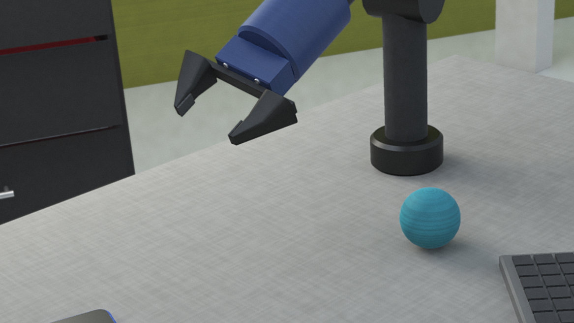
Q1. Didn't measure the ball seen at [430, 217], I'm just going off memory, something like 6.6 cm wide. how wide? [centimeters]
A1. I'd put it at 5.5 cm.

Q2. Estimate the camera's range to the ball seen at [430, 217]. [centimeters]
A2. 91.6 cm.

